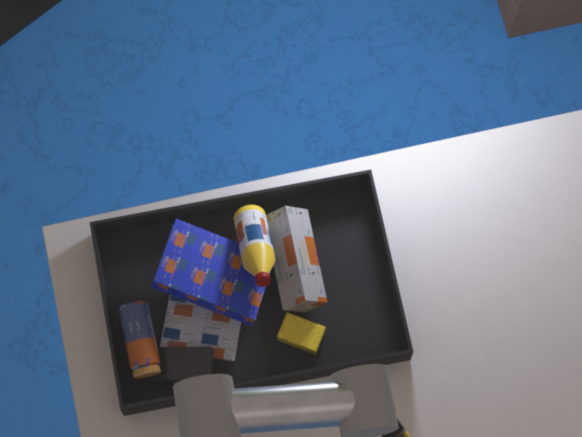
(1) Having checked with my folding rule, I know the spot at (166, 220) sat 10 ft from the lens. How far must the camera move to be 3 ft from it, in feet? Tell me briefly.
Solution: Going by the figure you gave, it's 7 ft.
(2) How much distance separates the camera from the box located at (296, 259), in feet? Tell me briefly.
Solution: The distance from the camera to the box located at (296, 259) is 9.6 ft.
